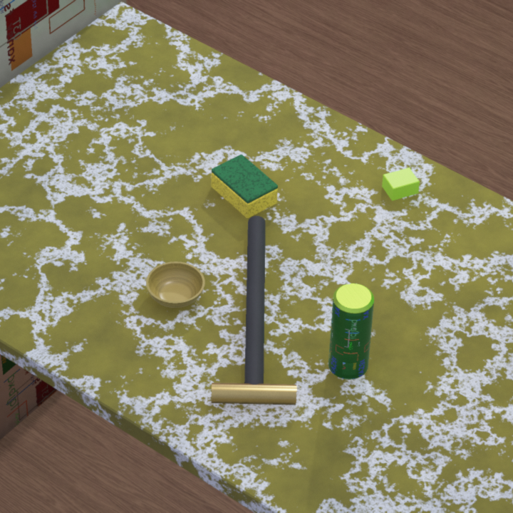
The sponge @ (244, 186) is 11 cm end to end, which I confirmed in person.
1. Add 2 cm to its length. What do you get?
13 cm
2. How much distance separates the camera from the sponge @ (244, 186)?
about 332 cm
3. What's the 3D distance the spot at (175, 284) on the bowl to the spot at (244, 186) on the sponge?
about 23 cm
